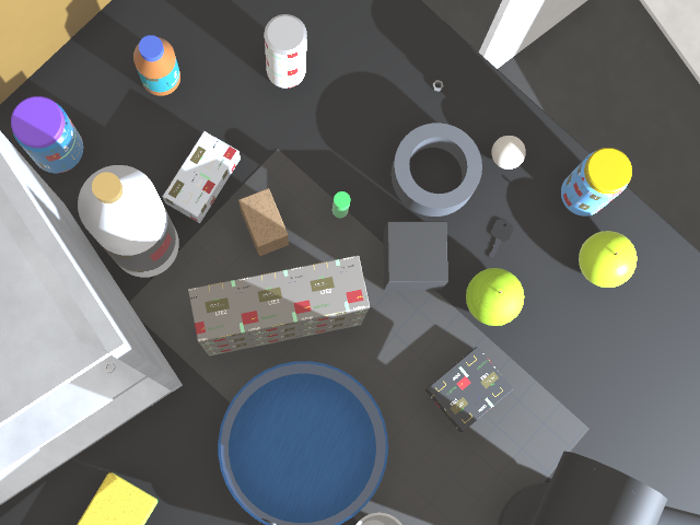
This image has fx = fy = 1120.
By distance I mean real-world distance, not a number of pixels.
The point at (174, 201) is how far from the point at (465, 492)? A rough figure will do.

~53 cm.

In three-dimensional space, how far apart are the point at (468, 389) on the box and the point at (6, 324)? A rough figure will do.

~67 cm.

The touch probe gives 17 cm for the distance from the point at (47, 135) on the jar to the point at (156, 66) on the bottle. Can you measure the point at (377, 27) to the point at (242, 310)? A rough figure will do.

~50 cm.

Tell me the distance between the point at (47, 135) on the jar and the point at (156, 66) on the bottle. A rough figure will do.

17 cm.

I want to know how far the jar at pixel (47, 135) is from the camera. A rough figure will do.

~139 cm.

